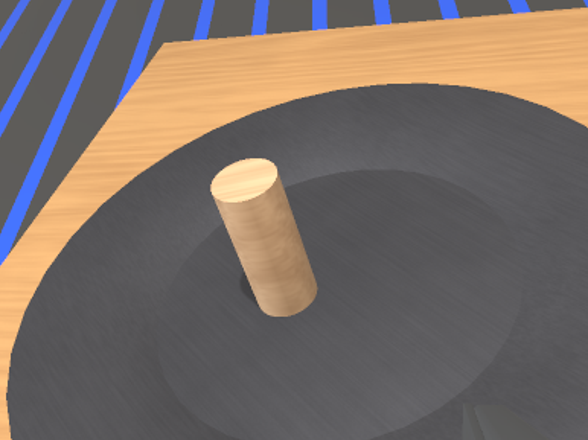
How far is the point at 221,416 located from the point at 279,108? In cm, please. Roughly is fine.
17
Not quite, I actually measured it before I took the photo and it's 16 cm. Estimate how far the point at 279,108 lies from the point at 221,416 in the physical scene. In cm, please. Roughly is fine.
16
